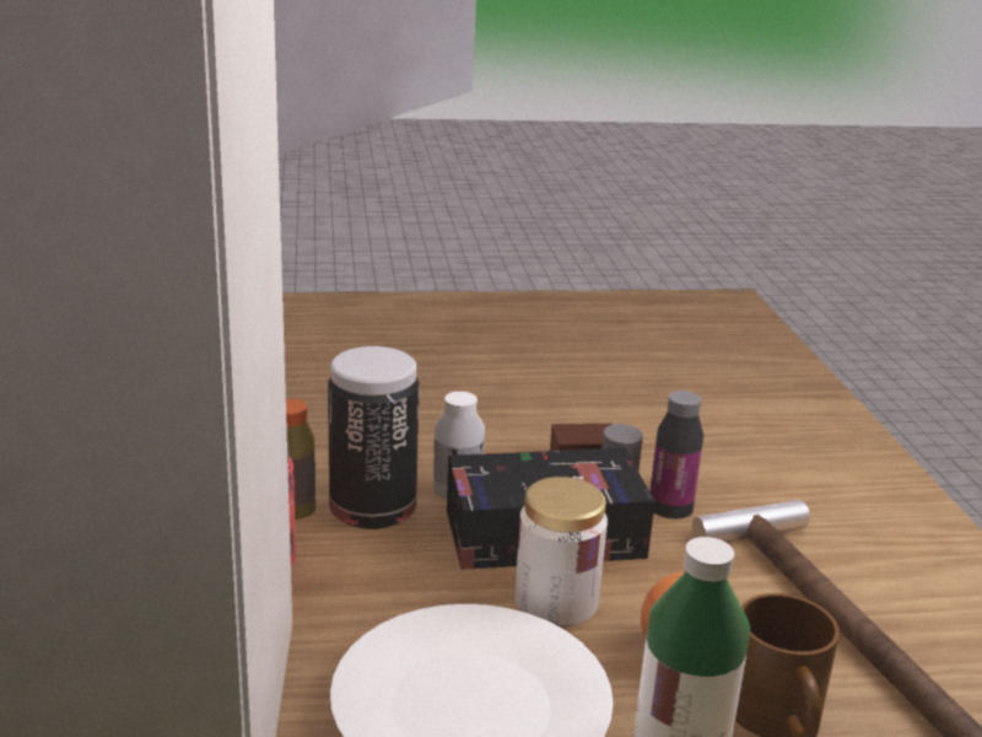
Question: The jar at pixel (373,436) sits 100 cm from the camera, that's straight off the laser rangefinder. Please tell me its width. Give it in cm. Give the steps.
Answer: Depth: about 100.0 cm (your figure)
Edges: (328, 437), (417, 437)
Apparent span = 417 - 328 = 89 px
Focal length: about 1160 px
Real span = depth * apparent span / focal length = 100.0 * 89 / 1160 = 7.7 cm
